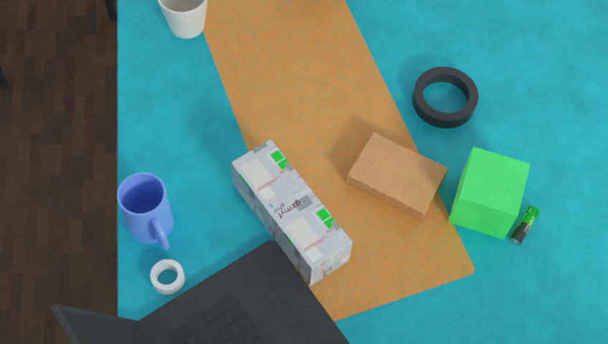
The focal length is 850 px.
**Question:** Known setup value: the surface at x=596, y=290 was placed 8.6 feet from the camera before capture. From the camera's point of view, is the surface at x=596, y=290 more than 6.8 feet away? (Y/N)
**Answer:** Y

